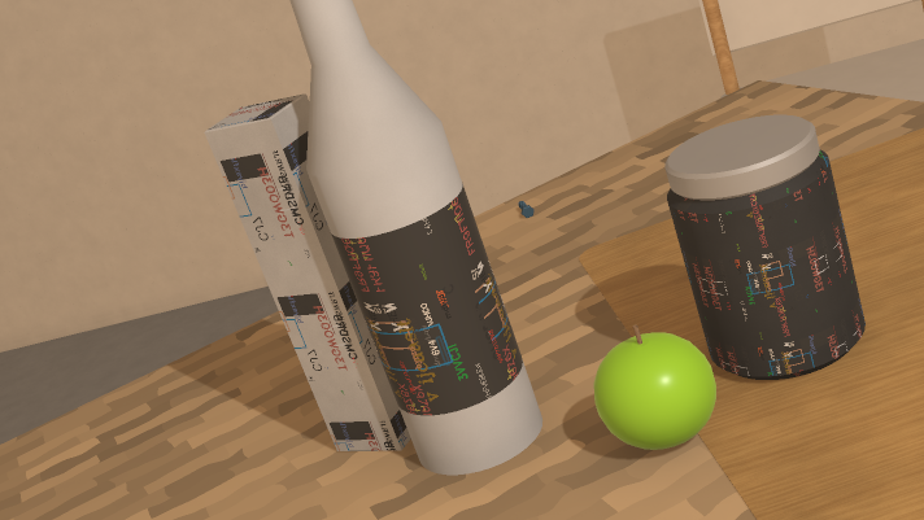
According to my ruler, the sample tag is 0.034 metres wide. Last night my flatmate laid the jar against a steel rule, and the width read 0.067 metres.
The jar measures 0.067 metres across.
